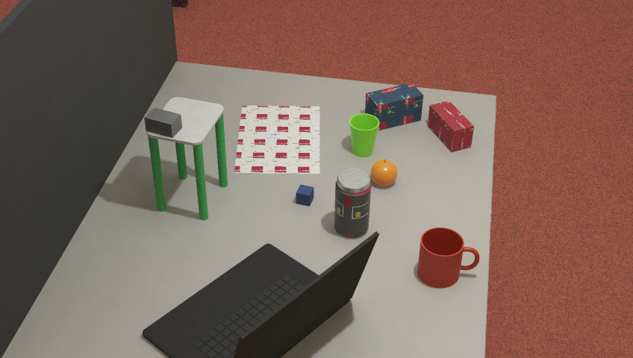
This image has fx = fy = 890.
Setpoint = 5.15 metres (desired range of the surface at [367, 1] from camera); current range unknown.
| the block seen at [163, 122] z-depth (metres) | 1.91 |
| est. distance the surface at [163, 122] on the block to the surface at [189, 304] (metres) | 0.39 |
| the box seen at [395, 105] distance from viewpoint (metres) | 2.31 |
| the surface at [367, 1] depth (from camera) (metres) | 4.23 |
